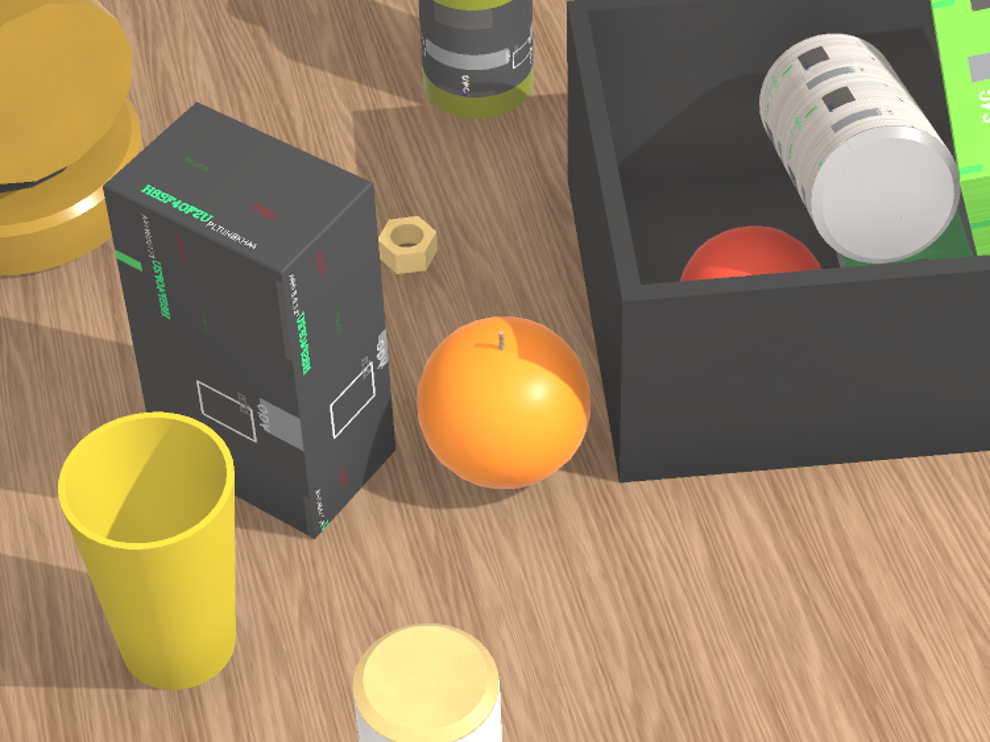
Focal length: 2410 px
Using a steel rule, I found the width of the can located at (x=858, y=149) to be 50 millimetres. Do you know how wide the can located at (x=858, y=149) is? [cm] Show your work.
Real size ≈ 5.0 cm (from the question)
Answer: 5.0 cm
